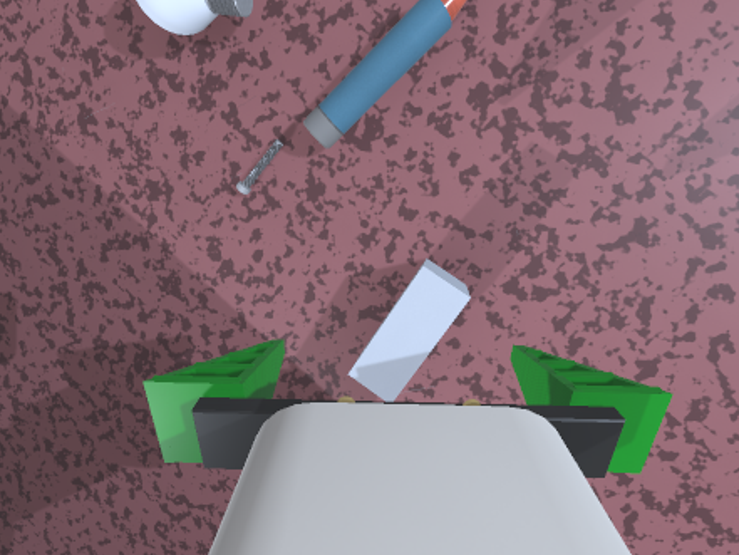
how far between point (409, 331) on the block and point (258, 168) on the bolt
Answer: 12.3 cm
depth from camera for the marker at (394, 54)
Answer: 16.3 cm
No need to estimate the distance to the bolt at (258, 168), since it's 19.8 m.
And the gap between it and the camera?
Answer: About 19.8 cm, going by the photo. Is 19.8 m a typo?
